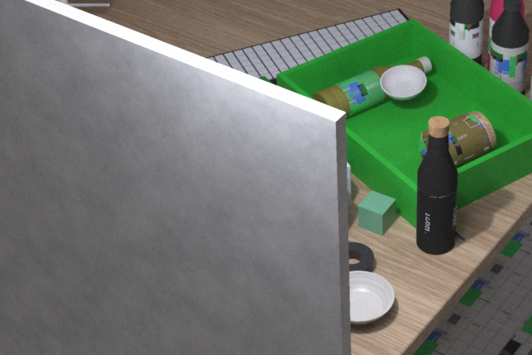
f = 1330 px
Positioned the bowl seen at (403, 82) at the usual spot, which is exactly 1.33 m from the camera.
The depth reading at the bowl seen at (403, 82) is 1.33 m.
